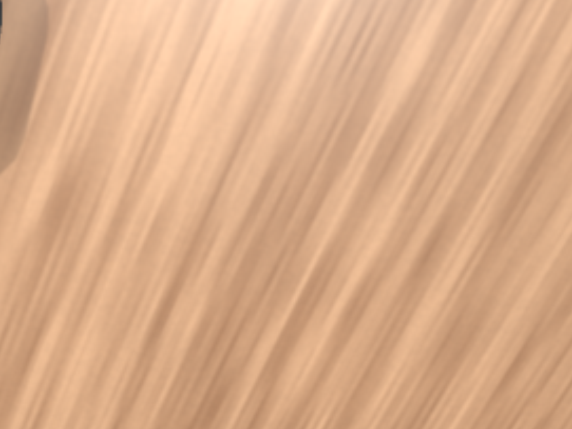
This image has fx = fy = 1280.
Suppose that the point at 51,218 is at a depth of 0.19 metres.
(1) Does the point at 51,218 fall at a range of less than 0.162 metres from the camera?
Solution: No.
